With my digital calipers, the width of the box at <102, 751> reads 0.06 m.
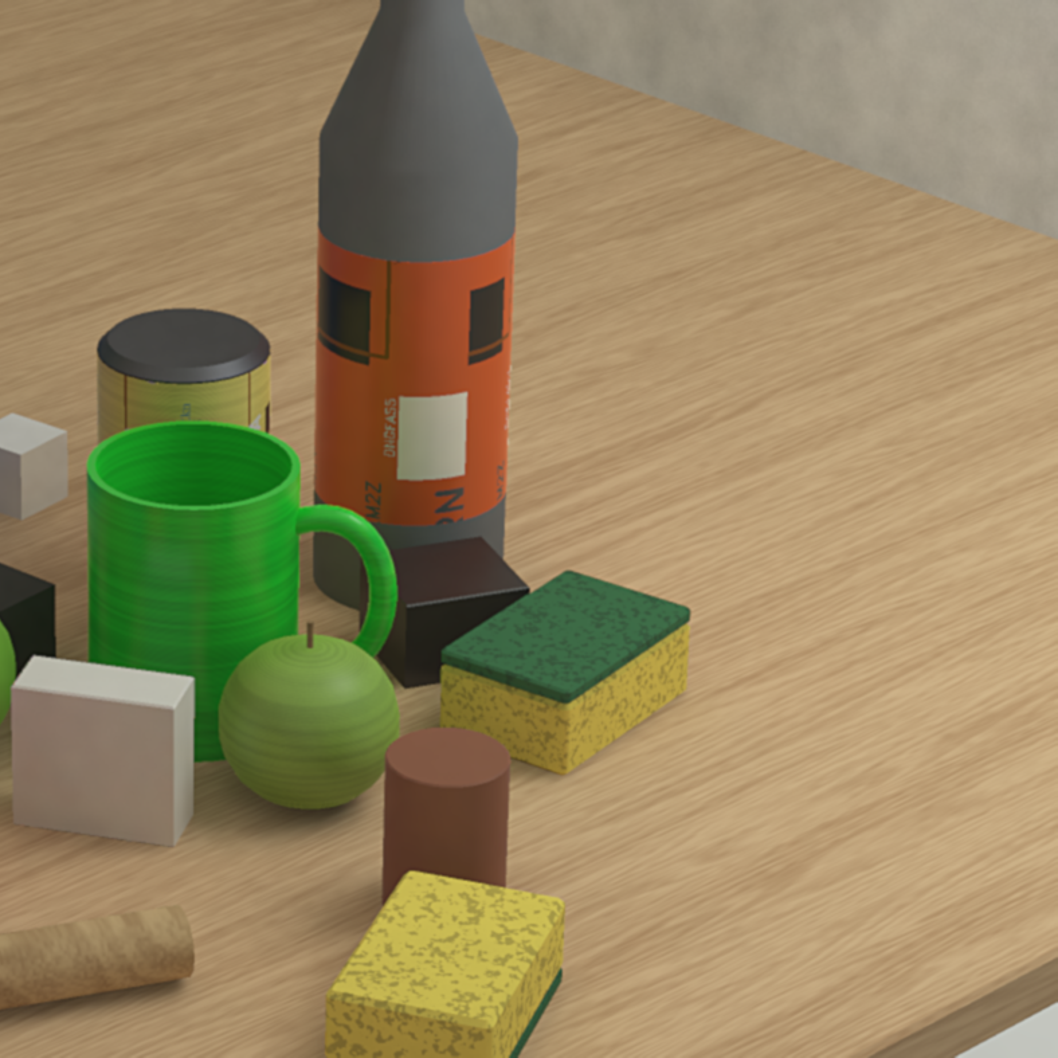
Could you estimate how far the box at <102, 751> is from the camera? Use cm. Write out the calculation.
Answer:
Real span = 6.0 cm (given)
Opposite edges: (12, 739), (192, 763)
Apparent span = sqrt((192 - 12)**2 + (763 - 739)**2) = 182 px
Focal length ~ 4610 px
Depth = focal length * real span / apparent span = 4610 * 6.0 / 182 = 152.0 cm
